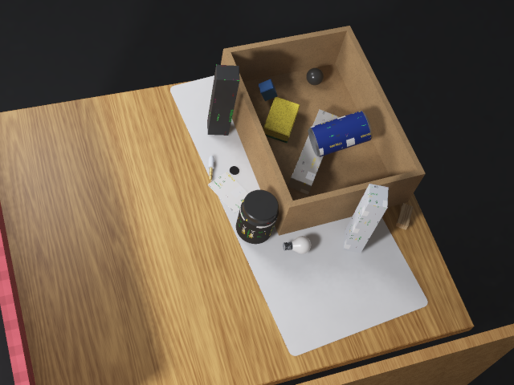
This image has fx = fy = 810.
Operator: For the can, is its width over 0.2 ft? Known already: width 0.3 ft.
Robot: Yes.
